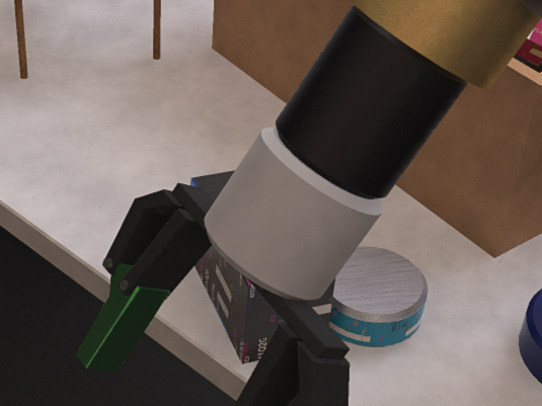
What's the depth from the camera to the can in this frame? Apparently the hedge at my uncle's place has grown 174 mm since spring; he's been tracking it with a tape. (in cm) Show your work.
Actual size ≈ 6.9 cm
Opposite edges: (333, 290), (424, 305)
Size in the image = sqrt((424 - 333)^2 + (305 - 290)^2) = 92 px
Focal length ≈ 1140 px
Depth = focal length * actual size / size in the image = 1140 * 6.9 / 92 = 85.5 cm
